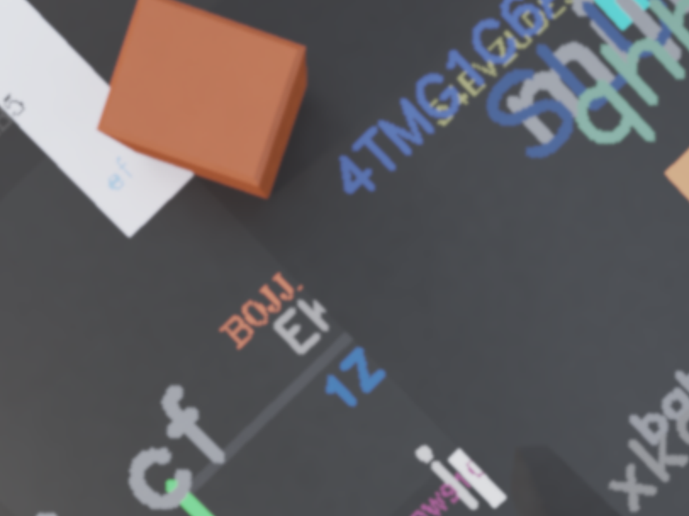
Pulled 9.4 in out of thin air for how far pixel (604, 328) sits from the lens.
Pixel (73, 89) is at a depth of 6.7 in.
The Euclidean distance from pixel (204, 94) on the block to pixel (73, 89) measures 1.9 in.
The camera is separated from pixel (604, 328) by 6.9 in.
